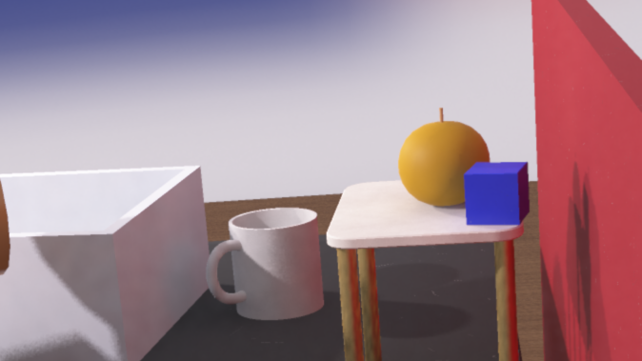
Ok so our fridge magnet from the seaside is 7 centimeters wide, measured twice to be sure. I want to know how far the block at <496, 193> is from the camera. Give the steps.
Real span ~ 4.3 cm
Edge pixels: (465, 193), (529, 193)
Span in the image = 529 - 465 = 64 px
Focal length ~ 1480 px
Distance from the camera = focal length * real span / span in the image = 1480 * 4.3 / 64 = 99.4 cm
